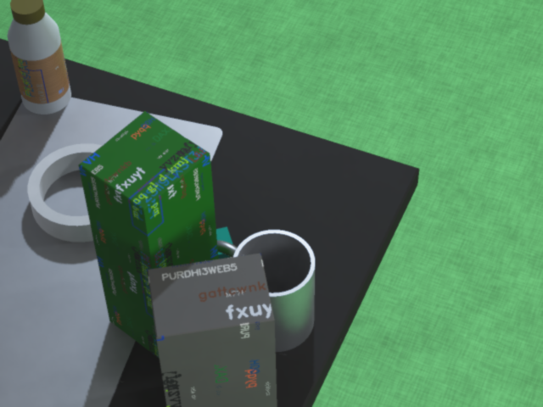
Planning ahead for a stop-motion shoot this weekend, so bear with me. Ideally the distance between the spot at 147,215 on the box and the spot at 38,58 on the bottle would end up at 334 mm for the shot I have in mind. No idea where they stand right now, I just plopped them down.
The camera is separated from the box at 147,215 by 960 mm.
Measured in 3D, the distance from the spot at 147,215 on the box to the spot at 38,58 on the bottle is 336 mm.
